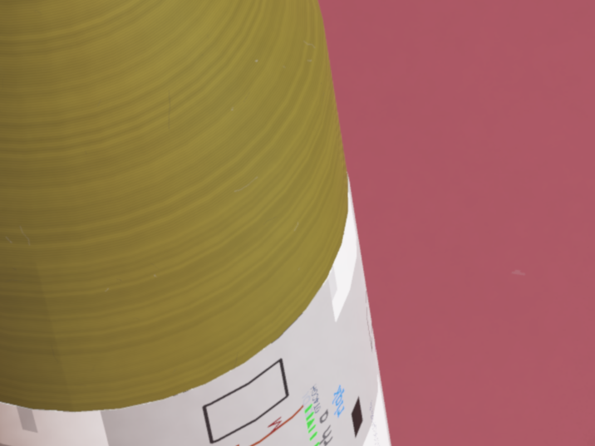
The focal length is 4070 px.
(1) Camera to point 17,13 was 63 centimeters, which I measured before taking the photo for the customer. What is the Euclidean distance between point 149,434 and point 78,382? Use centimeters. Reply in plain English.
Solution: Measured point to point, point 149,434 and point 78,382 are 1.9 centimetres apart.
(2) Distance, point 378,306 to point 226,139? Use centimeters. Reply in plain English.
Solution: Taking depth into account, point 378,306 and point 226,139 are 25.9 centimetres apart.
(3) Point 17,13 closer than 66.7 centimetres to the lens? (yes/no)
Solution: Yes
